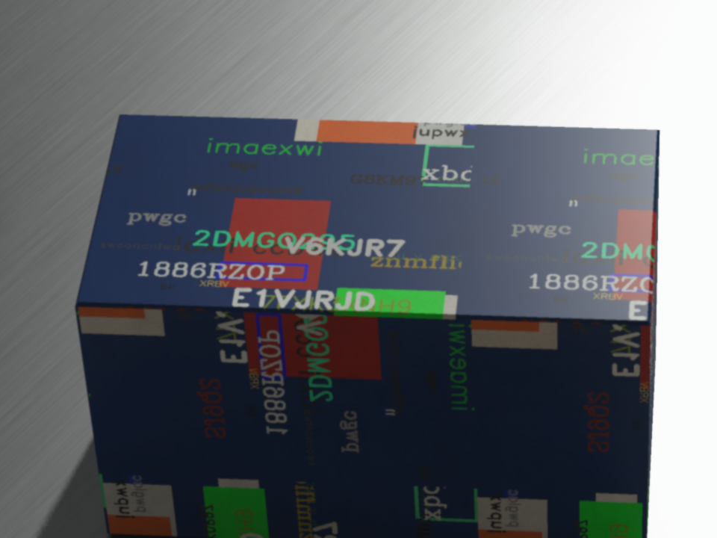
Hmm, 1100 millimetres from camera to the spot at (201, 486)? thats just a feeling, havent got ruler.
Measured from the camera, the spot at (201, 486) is 783 millimetres away.
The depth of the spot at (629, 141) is 779 millimetres.
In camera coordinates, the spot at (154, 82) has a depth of 921 millimetres.
